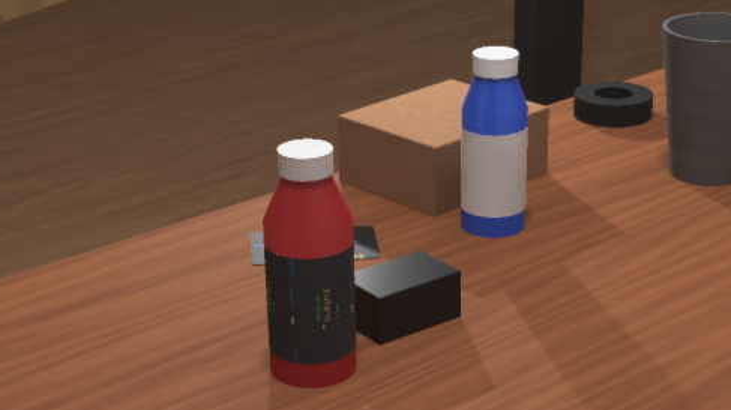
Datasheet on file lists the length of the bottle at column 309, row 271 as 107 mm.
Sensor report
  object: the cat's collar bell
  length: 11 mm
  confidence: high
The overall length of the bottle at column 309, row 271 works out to 107 mm.
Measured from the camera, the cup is 812 mm away.
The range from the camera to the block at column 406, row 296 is 672 mm.
